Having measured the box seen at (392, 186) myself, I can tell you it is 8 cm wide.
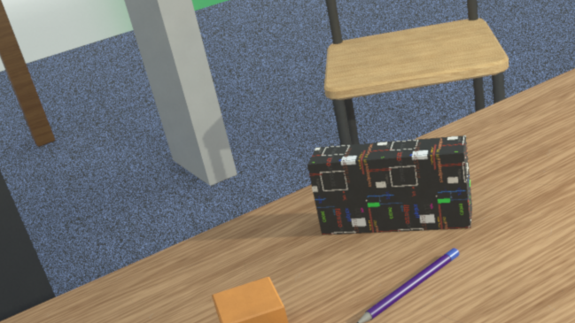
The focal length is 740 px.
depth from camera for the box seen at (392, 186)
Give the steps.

Real size: about 8.0 cm (your figure)
Endpoints: (386, 141), (393, 231)
Apparent size = sqrt((393 - 386)^2 + (231 - 141)^2) = 90 px
Depth = focal length * real size / apparent size = 740 * 8.0 / 90 = 65.8 cm
